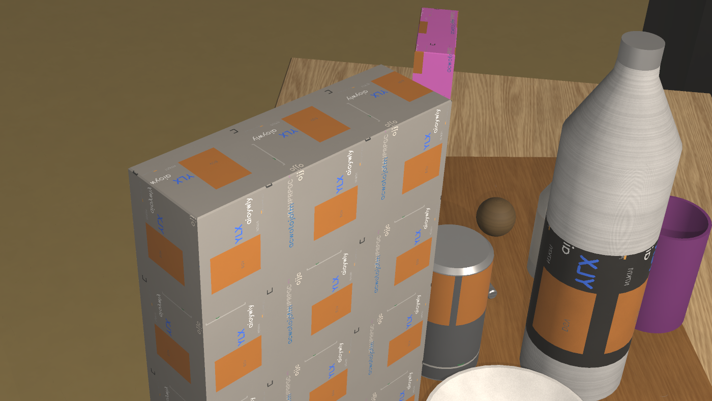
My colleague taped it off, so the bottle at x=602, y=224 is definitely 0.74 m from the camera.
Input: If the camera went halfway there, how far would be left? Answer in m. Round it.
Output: 0.37
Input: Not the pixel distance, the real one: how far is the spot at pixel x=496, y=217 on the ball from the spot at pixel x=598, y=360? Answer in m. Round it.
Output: 0.22
